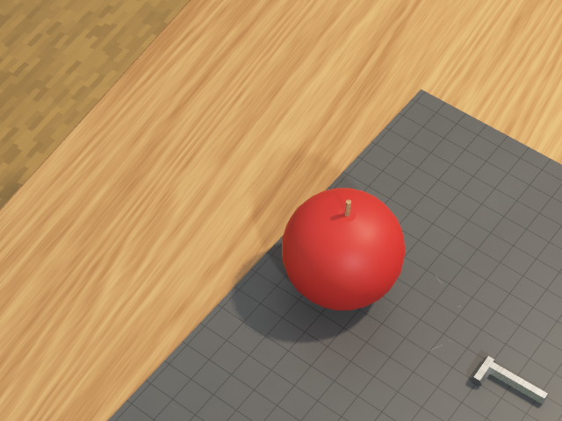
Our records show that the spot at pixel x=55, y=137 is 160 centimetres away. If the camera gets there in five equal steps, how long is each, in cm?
32 cm
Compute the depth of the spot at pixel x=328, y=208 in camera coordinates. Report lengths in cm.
approximately 61.6 cm
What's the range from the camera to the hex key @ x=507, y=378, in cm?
approximately 61.8 cm
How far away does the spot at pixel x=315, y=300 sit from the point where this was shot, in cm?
approximately 62.4 cm
